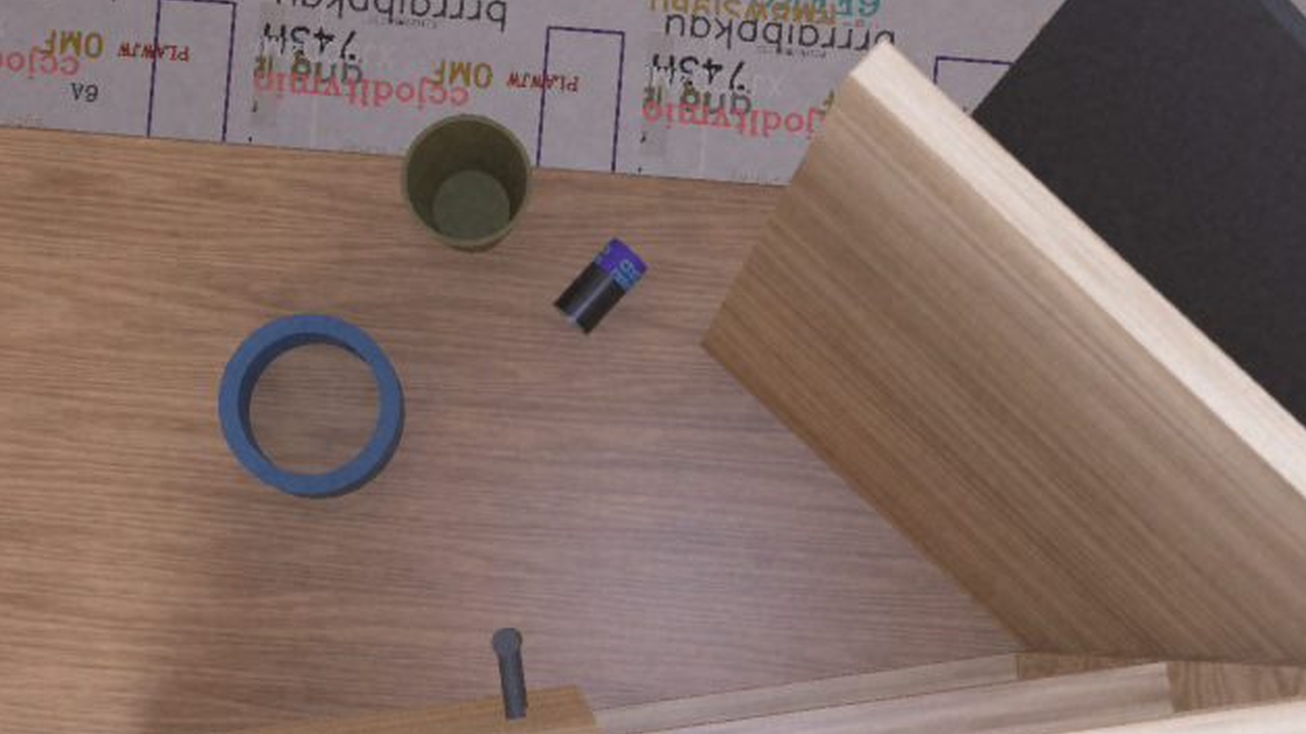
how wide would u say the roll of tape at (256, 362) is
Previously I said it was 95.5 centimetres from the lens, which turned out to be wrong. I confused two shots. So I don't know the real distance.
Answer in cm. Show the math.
Distance from the camera ≈ 115.3 cm
Edge pixels: (230, 364), (395, 446)
Span in pixels = √((395 - 230)² + (446 - 364)²) = 184 px
Focal length ≈ 2170 px
Actual span = distance from the camera × span in pixels / focal length = 115.3 × 184 / 2170 = 9.8 cm
